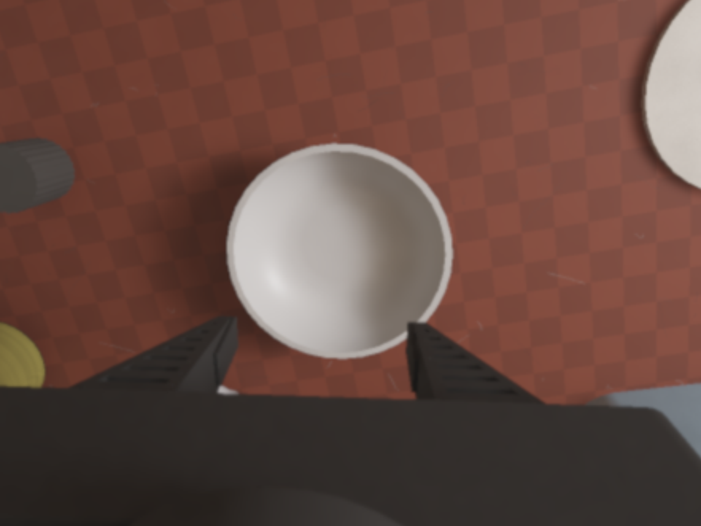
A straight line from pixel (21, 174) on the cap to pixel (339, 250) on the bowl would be 14.9 cm long.
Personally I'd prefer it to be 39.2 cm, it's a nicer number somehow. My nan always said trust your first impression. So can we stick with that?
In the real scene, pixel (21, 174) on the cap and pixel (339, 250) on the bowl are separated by 14.9 cm, point to point.
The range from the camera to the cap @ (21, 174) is 22.5 cm.
